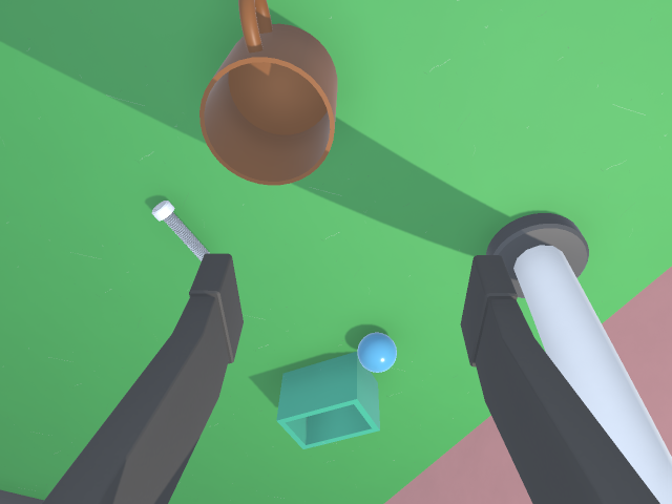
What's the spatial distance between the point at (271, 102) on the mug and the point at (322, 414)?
37.9cm
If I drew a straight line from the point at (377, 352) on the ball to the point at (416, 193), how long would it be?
17.7cm
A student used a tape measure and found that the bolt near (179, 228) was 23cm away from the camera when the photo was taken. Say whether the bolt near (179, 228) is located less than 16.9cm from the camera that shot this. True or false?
false
